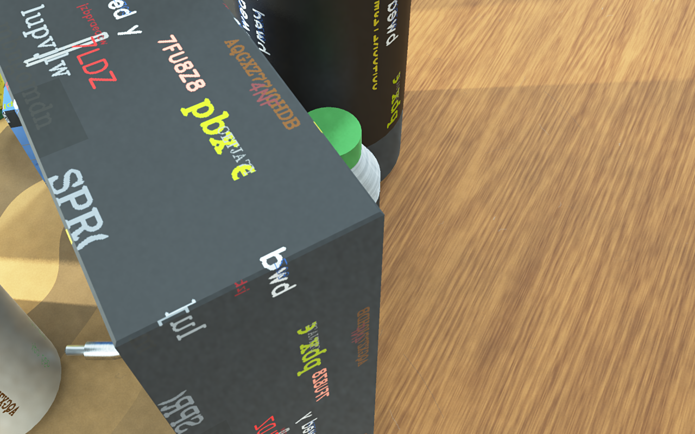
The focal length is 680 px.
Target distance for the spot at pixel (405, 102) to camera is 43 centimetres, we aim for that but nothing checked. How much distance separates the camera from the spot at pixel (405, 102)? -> around 45 centimetres
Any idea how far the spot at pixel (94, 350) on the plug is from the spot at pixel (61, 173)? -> around 20.6 centimetres
